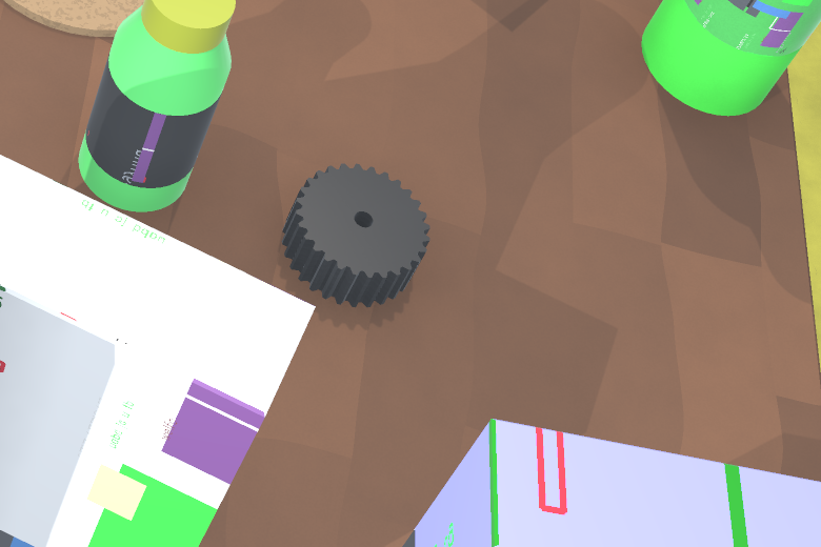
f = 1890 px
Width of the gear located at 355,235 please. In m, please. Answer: 0.051
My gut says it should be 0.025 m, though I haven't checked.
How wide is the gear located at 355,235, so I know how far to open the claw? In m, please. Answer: 0.051
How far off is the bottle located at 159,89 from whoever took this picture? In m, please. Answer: 0.648
